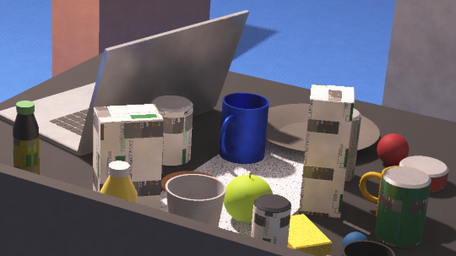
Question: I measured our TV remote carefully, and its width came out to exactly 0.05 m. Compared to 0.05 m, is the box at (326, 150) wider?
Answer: Yes.

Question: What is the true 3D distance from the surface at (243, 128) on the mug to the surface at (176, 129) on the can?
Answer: 0.12 m.

